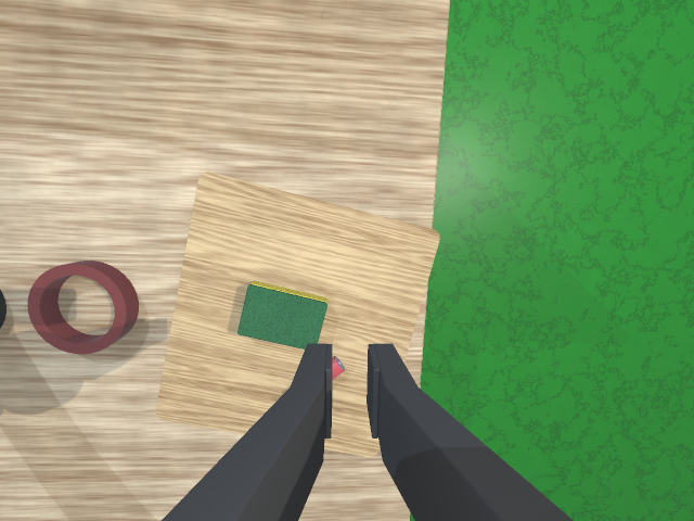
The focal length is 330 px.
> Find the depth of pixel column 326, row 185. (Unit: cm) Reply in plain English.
The camera is 36.9 cm from pixel column 326, row 185.
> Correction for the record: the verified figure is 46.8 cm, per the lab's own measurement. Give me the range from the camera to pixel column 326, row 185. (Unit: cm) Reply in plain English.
Based on your figure, 46.8 cm.
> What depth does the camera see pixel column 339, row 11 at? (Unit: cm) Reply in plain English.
It's 43.5 cm away.
